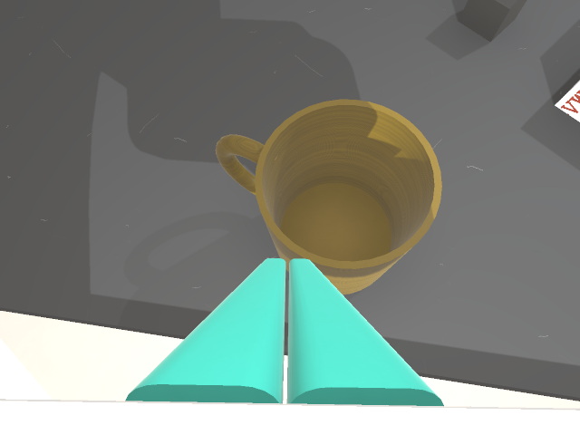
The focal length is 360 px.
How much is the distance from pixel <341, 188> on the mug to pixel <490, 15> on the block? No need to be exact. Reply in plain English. Close to 17 centimeters.
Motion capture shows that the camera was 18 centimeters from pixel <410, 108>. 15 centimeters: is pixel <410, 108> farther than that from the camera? yes
